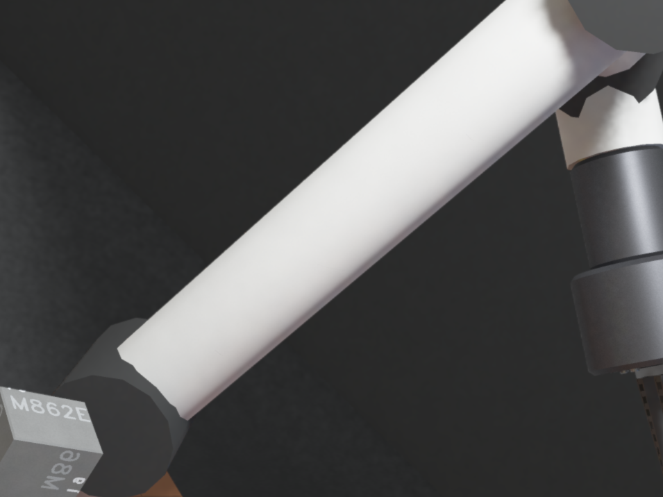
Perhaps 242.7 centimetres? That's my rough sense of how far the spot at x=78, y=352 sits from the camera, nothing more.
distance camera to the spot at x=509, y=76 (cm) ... 56.6
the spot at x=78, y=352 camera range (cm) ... 270.2
